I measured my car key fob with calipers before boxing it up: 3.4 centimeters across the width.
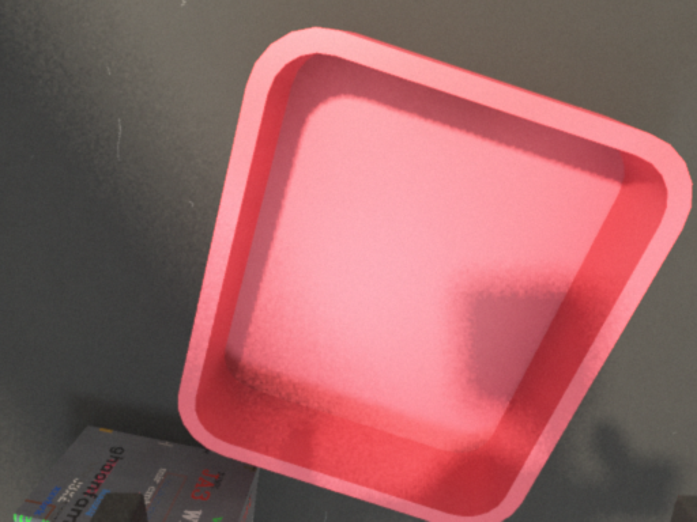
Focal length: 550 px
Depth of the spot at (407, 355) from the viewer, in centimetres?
The camera is 25.7 centimeters from the spot at (407, 355).
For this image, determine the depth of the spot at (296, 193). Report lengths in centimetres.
Estimated at 23.4 centimeters.
